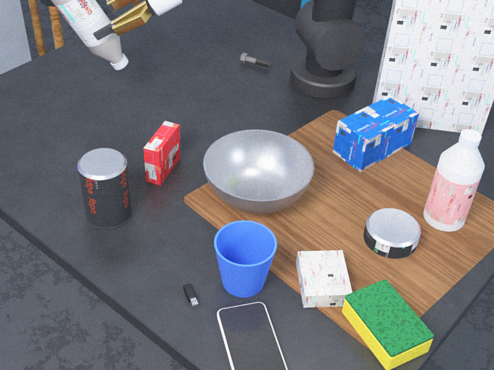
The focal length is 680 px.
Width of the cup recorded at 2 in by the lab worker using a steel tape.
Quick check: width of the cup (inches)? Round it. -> 2 in wide.
